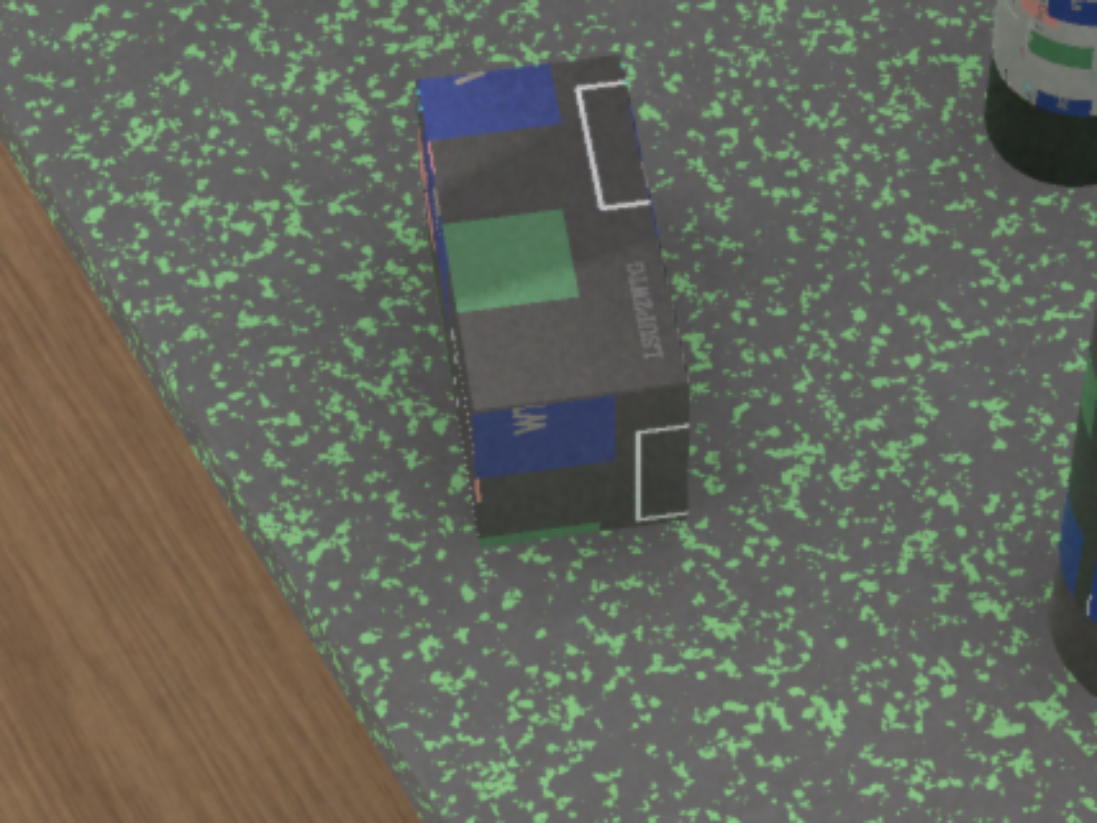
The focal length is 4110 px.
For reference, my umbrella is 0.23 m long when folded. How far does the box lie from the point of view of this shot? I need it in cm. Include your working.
Physical size ~ 7.5 cm
Endpoints: (443, 317), (668, 280)
Size in pixels = sqrt((668 - 443)**2 + (317 - 280)**2) = 228 px
Distance = focal length * physical size / size in pixels = 4110 * 7.5 / 228 = 135.2 cm
